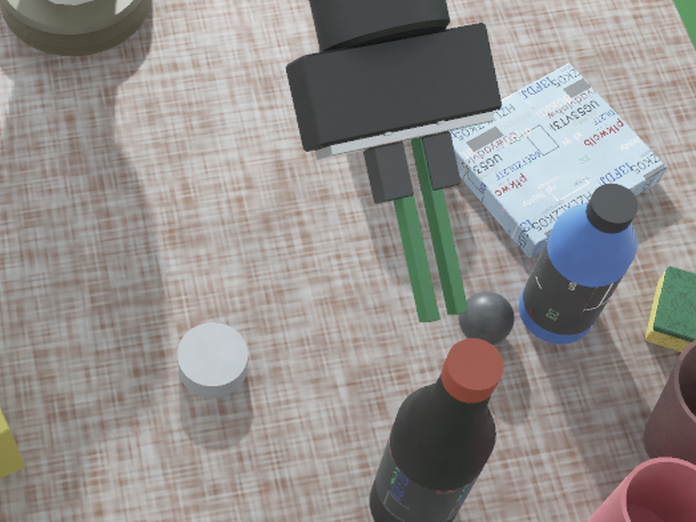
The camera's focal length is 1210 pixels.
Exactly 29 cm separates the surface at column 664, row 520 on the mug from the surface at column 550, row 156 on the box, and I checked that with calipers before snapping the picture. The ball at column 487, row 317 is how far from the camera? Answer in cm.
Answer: 86.4 cm
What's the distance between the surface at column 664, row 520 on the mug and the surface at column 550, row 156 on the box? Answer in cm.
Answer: 29 cm
